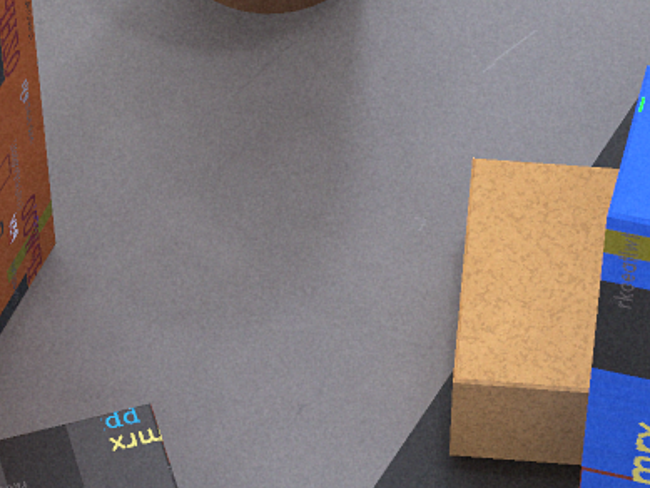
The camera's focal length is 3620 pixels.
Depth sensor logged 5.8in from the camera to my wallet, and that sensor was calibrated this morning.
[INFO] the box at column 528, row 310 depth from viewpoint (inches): 33.8
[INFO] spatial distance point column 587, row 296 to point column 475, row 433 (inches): 1.7
